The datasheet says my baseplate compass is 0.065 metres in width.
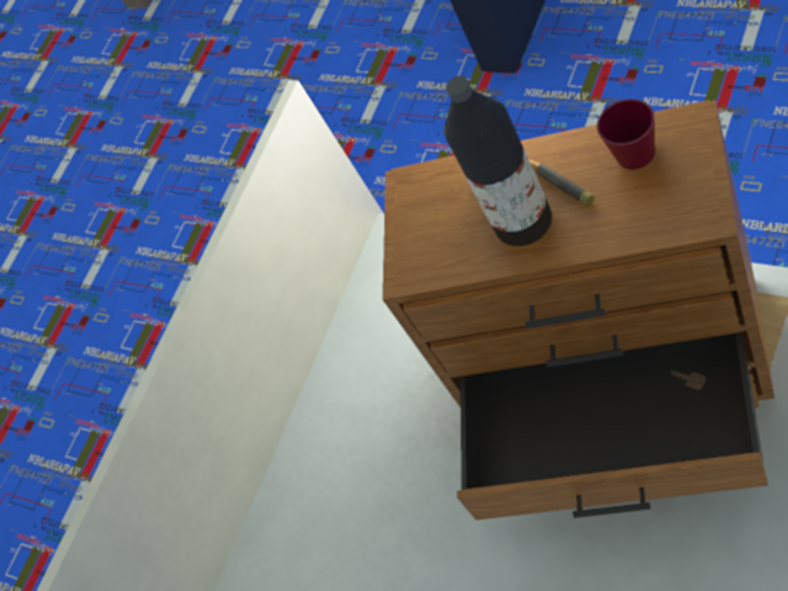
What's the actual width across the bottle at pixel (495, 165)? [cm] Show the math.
Distance from the camera ~ 159.1 cm
Endpoints: (465, 174), (522, 145)
Size in the image = sqrt((522 - 465)**2 + (174 - 145)**2) = 64 px
Focal length ~ 1200 px
True size = distance from the camera * size in the image / focal length = 159.1 * 64 / 1200 = 8.5 cm
